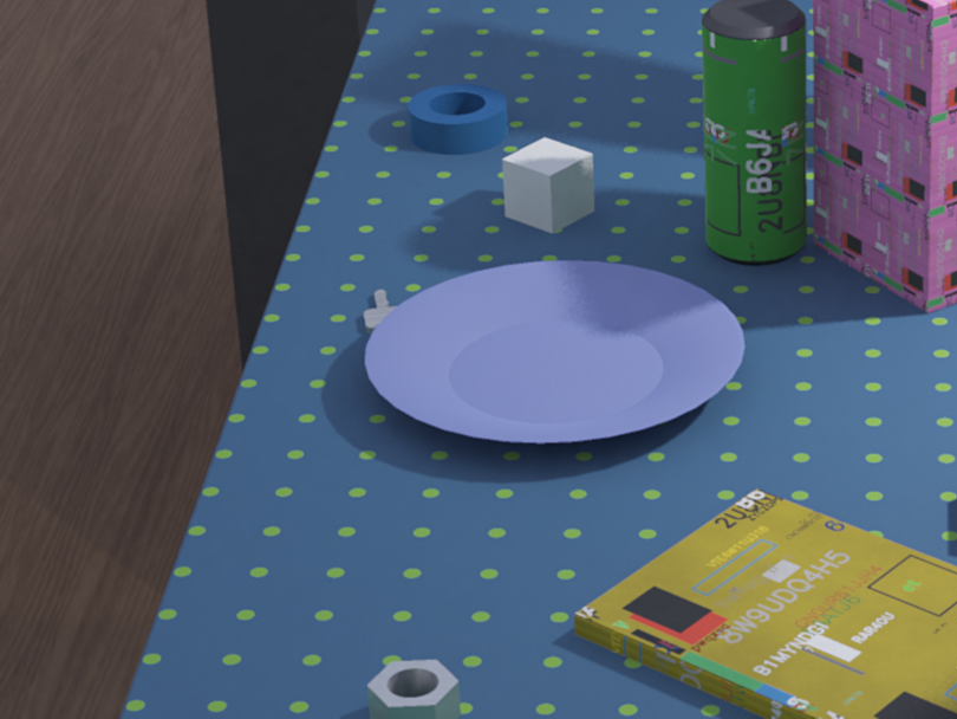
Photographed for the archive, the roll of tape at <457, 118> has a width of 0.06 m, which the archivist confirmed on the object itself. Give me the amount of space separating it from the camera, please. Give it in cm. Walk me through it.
True size = 6.0 cm (from the question)
Endpoints: (409, 119), (506, 119)
Apparent size = 506 − 409 = 97 px
Focal length ≈ 3130 px
Distance = focal length × true size ÷ apparent size = 3130 × 6.0 ÷ 97 = 193.6 cm
